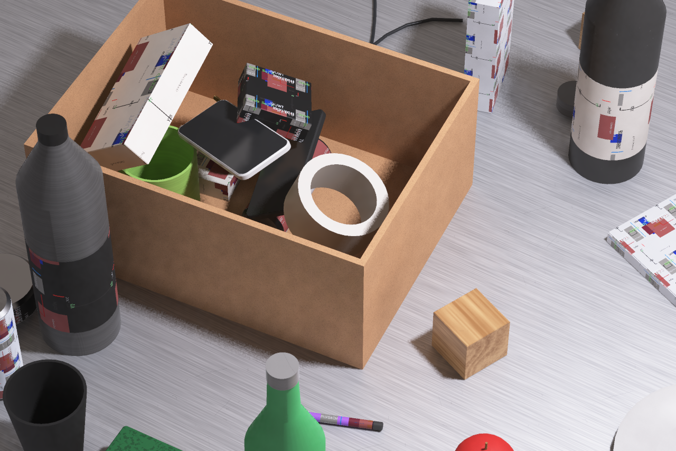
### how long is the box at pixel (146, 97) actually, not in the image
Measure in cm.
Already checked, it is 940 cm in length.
Roughly 18 cm. The 940 cm figure must have the wrong number or unit.

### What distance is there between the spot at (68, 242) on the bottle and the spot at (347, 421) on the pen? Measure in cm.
Roughly 35 cm.

